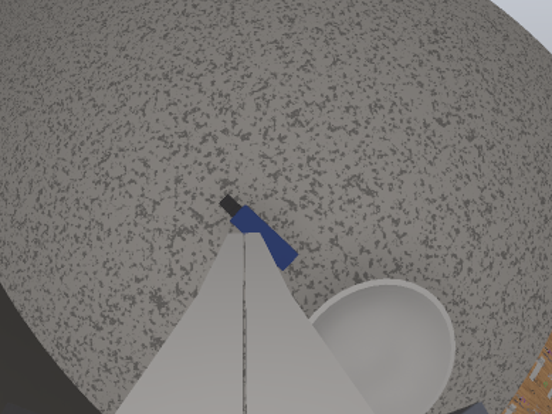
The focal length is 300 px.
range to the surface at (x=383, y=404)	145 mm
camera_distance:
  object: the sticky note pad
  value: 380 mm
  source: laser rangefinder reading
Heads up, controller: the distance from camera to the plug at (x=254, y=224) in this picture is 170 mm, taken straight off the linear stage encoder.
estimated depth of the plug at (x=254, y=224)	170 mm
